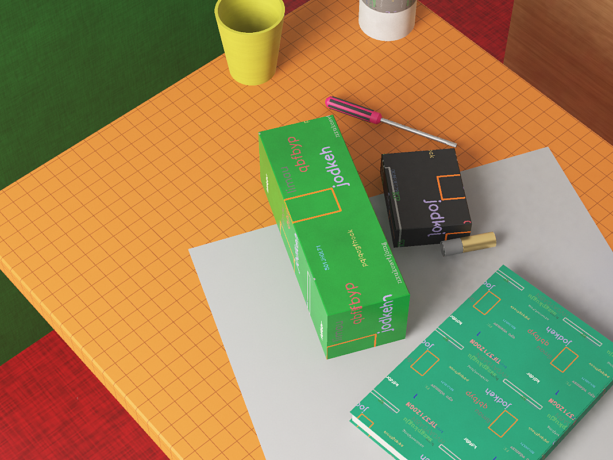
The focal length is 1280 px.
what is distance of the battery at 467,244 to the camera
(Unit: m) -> approximately 1.175m
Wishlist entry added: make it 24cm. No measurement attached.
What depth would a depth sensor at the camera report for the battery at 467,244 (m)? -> approximately 1.175m
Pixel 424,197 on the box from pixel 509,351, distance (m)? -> approximately 0.172m
